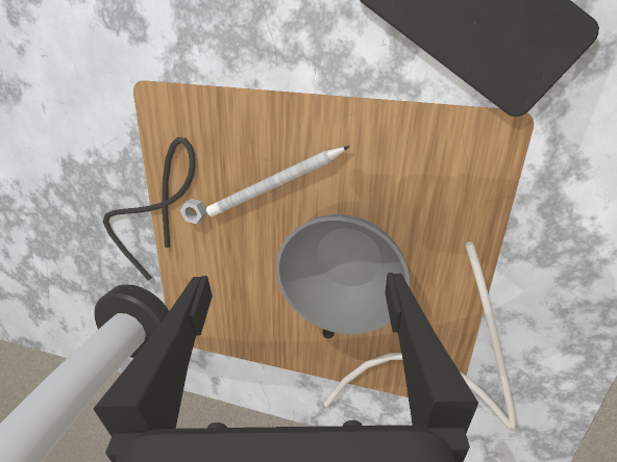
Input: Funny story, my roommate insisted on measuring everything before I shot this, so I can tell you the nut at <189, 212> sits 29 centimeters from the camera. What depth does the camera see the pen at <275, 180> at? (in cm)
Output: 25.4 cm.
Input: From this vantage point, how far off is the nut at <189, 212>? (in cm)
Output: 29 cm.
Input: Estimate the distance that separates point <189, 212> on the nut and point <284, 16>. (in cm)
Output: 15 cm.
